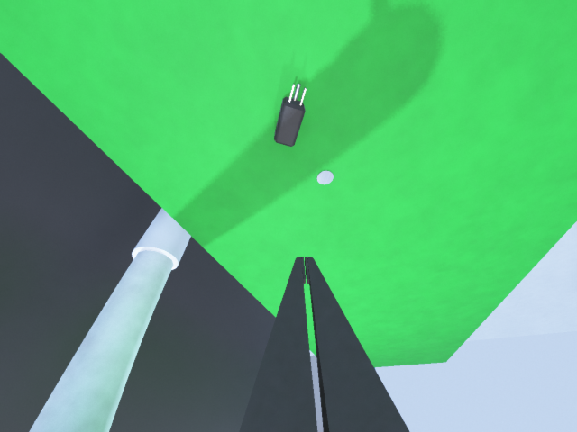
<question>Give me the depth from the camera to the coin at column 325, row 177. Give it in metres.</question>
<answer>approx. 0.31 m</answer>
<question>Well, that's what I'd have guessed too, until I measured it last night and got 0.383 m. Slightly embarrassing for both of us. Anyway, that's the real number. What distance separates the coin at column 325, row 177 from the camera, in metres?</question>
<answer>0.383 m</answer>
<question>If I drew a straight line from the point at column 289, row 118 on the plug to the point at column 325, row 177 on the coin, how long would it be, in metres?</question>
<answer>approx. 0.14 m</answer>
